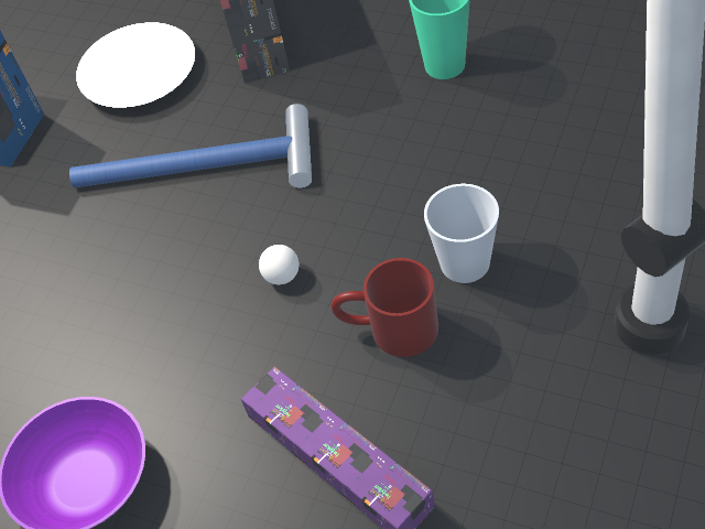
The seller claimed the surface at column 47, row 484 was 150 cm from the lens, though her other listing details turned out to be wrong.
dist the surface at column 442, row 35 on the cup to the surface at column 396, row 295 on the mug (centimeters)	33.2
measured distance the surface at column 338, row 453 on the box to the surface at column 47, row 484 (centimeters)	29.3
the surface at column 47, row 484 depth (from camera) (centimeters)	100.8
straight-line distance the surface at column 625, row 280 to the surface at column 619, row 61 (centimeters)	32.3
